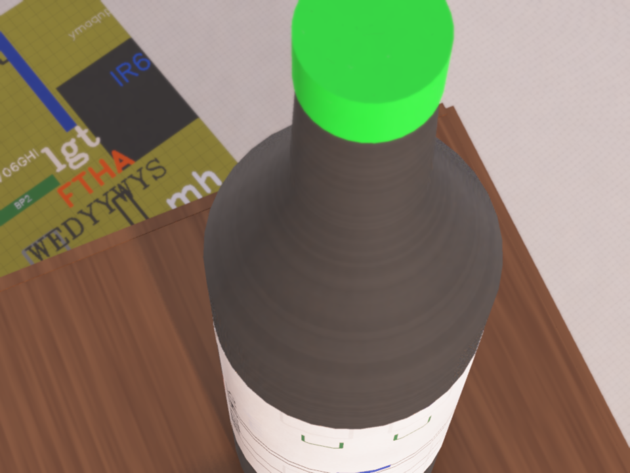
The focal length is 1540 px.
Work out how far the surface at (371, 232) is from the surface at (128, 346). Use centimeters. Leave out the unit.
25.5
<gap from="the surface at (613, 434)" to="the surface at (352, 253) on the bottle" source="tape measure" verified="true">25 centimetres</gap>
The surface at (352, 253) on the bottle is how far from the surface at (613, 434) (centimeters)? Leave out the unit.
25
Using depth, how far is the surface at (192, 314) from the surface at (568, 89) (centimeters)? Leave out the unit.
172.7
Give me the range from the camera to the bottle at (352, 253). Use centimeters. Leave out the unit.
33.6
